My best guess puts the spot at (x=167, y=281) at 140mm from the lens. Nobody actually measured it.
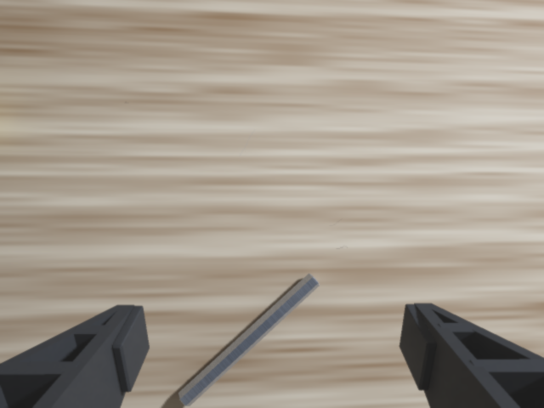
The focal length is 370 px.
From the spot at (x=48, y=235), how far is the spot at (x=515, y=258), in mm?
~221mm
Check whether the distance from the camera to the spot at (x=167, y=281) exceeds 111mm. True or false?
true
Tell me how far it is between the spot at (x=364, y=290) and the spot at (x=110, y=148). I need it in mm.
~136mm
